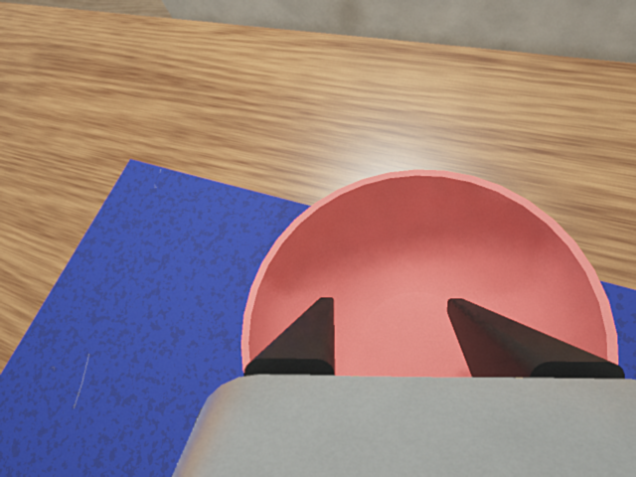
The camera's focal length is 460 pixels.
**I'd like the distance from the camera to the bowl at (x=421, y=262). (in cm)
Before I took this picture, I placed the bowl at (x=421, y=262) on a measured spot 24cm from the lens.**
24cm

